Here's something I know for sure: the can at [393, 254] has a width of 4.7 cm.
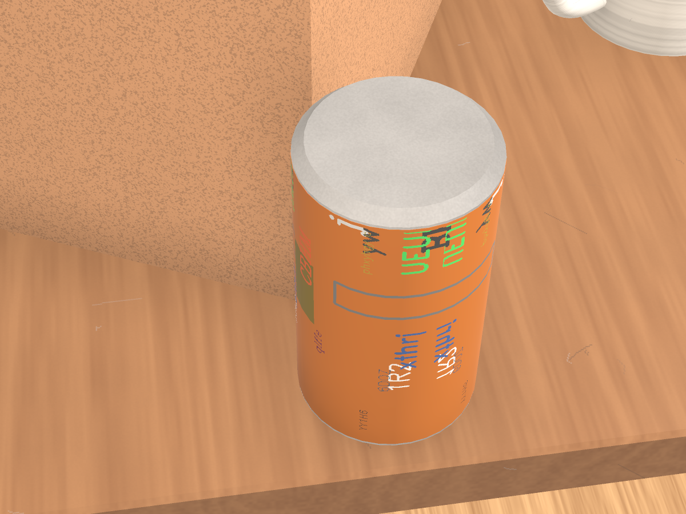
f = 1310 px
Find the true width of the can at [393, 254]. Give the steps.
True size ≈ 4.7 cm (from the question)
So the width is 4.7 cm.
